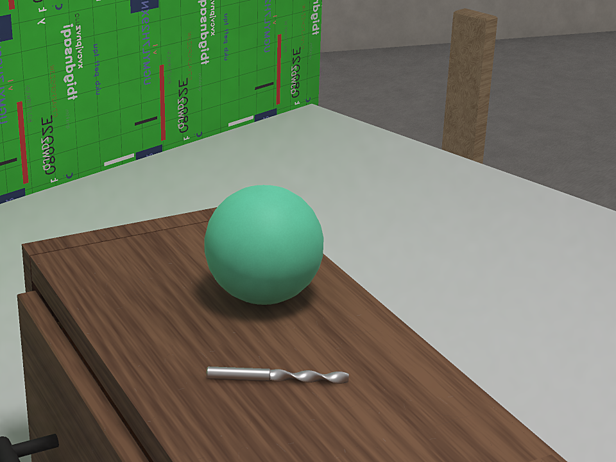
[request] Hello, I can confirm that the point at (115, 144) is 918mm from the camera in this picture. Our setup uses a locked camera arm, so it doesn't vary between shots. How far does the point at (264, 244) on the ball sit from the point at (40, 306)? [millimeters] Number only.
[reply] 114
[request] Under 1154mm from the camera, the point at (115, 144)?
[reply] yes
